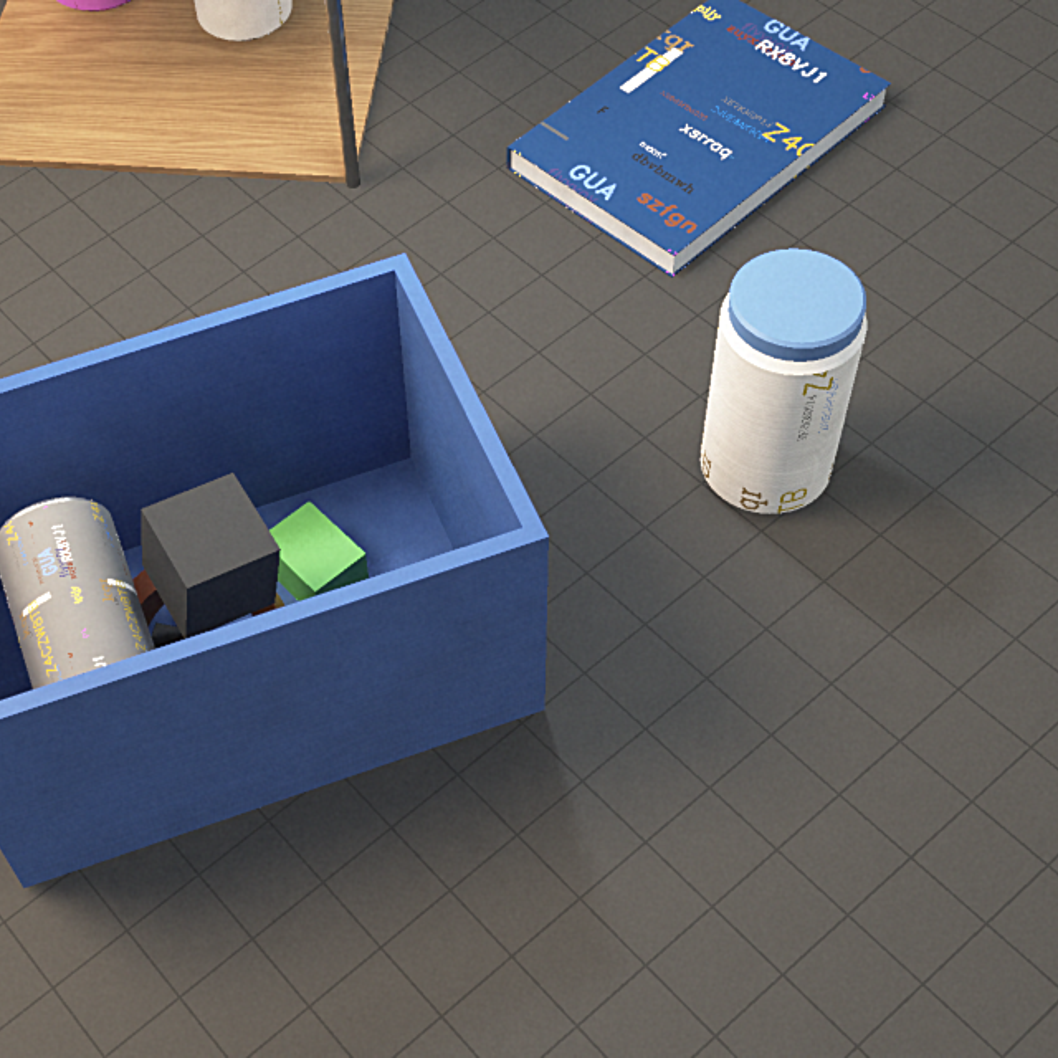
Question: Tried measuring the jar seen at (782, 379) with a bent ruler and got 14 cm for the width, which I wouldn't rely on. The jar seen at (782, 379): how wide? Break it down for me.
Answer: Distance from the camera ≈ 92.3 cm
Edges: (714, 364), (849, 397)
Size in the image = √((849 - 714)² + (397 - 364)²) = 139 px
Focal length ≈ 1700 px
Physical size = distance from the camera · size in the image / focal length = 92.3 · 139 / 1700 = 7.5 cm
